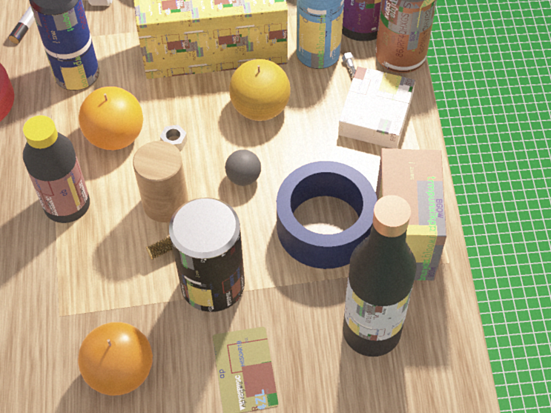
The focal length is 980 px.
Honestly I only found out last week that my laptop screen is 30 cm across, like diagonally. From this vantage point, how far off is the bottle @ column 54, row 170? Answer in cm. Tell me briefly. Depth: 98.3 centimetres.
